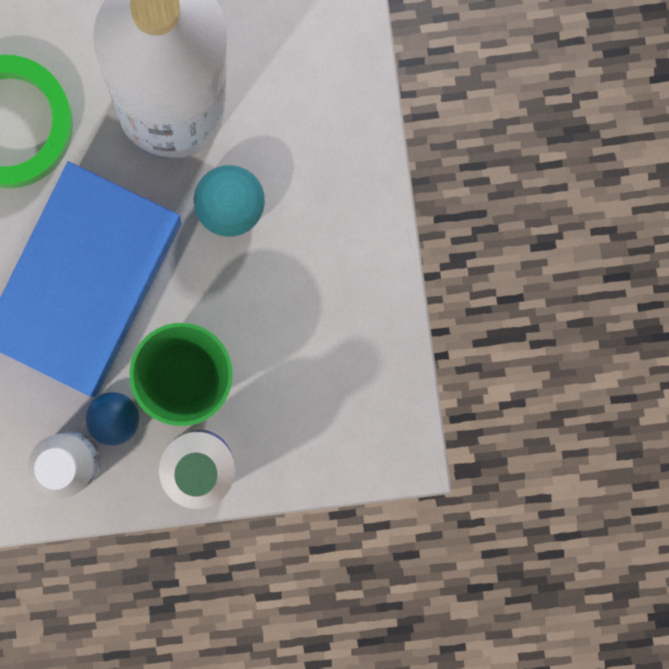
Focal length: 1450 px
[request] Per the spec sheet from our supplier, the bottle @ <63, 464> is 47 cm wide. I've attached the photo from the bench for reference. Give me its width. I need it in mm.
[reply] About 47 mm, going by the photo. Is 47 cm a typo?
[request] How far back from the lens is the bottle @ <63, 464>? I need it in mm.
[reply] About 1059 mm.
